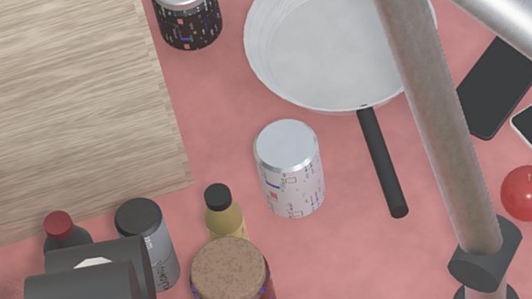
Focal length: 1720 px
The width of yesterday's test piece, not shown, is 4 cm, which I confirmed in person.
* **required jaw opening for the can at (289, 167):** 7 cm
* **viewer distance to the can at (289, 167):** 195 cm
